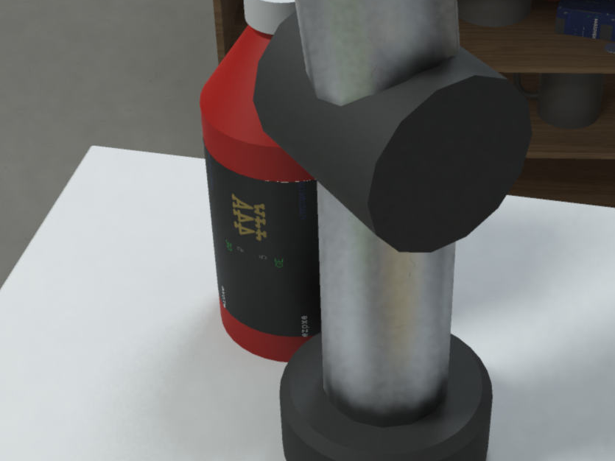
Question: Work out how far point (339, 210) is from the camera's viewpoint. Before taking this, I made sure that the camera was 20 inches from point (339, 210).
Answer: 20 inches

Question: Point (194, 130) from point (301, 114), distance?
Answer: 94.3 inches

